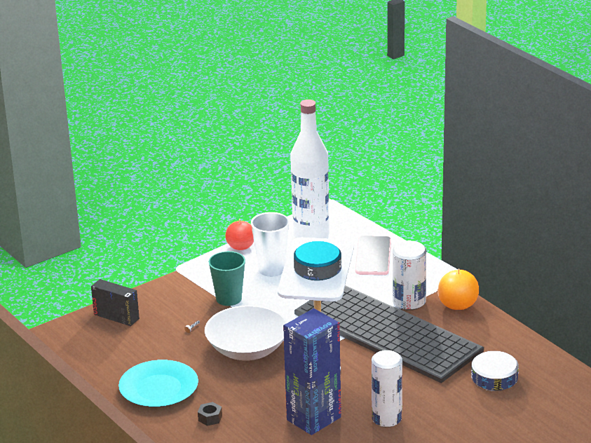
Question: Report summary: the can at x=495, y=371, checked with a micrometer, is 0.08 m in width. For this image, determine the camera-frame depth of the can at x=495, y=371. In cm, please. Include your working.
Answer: Actual size = 8.0 cm (from the question)
Opposite edges: (472, 371), (517, 371)
Apparent size = 517 - 472 = 45 px
Focal length ≈ 1780 px
Distance from the camera = focal length * actual size / apparent size = 1780 * 8.0 / 45 = 316.4 cm
